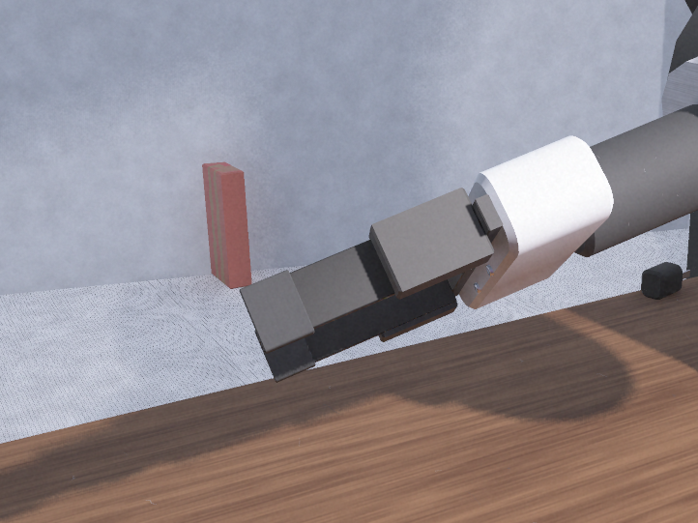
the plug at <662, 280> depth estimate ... 86 cm
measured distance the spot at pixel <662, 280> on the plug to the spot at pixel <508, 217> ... 53.6 cm
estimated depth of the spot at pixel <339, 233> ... 298.1 cm
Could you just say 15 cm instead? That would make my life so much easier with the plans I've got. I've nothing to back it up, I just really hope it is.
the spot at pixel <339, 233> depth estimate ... 298.1 cm
